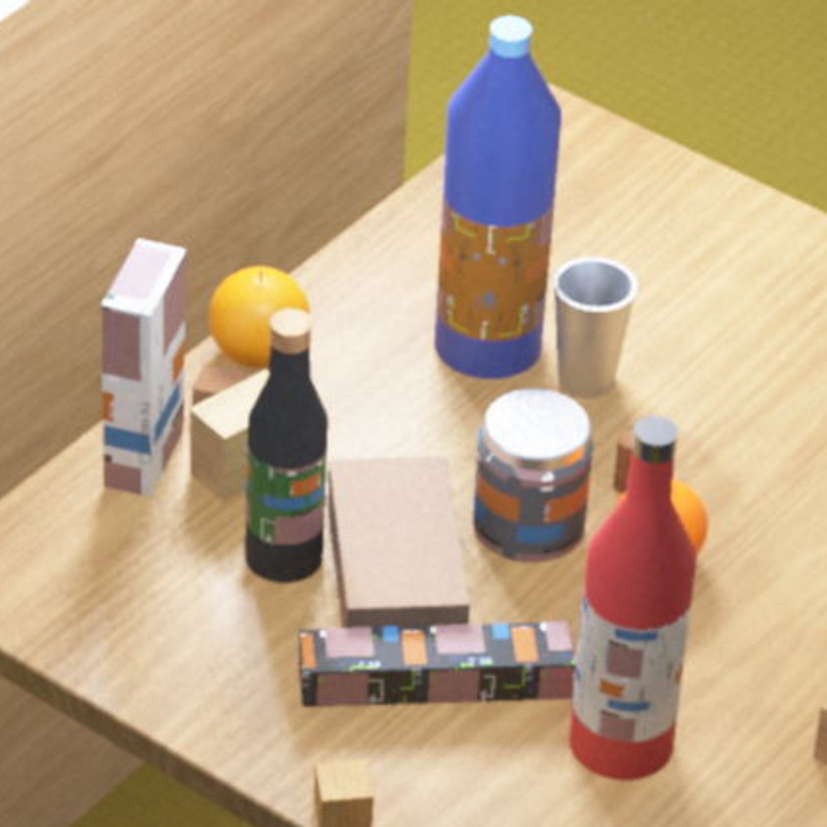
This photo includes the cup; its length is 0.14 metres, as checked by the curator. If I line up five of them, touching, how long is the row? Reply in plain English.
That comes to 0.7 metres.
